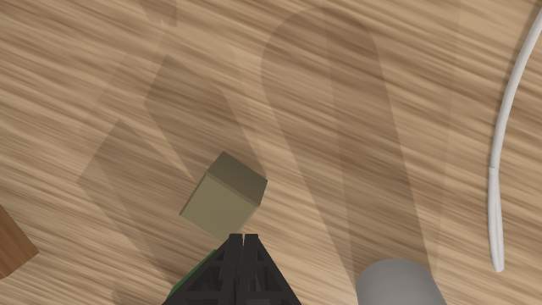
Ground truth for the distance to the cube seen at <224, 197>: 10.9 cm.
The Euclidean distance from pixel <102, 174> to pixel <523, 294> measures 21.9 cm.
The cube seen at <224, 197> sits 10.9 cm from the camera.
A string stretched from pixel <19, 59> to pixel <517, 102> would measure 21.3 cm.
